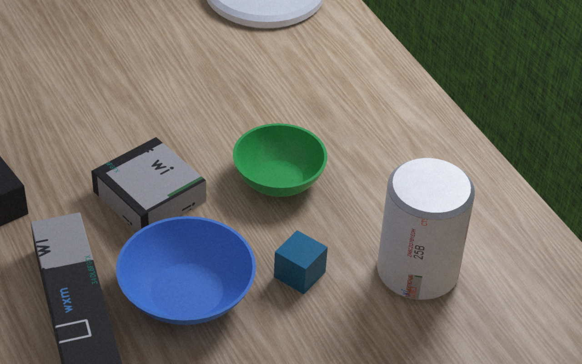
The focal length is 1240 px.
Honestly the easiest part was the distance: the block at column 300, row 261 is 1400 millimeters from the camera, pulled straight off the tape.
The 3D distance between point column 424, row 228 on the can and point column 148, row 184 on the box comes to 352 millimeters.
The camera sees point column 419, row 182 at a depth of 1357 millimeters.
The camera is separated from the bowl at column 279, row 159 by 1575 millimeters.
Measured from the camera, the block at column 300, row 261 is 1400 millimeters away.
